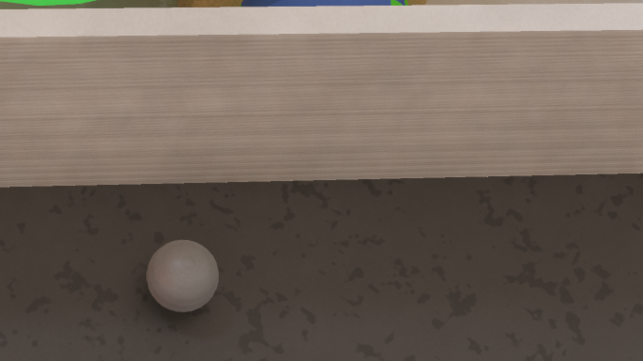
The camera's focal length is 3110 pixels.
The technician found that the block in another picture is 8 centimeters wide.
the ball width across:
2.5 centimeters
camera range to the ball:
106.9 centimeters
